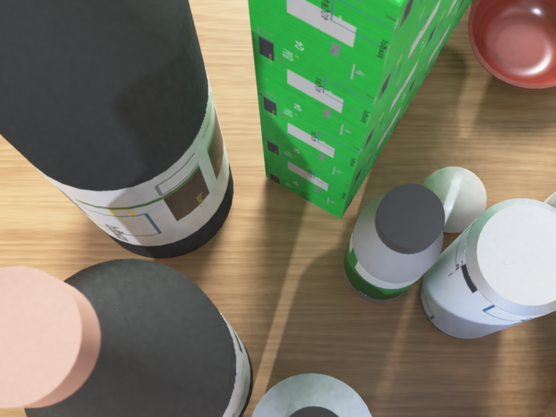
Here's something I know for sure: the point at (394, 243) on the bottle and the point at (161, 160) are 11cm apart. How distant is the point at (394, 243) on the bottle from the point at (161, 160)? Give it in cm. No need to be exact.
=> 11cm
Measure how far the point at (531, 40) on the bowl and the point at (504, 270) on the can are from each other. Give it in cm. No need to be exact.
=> 23cm
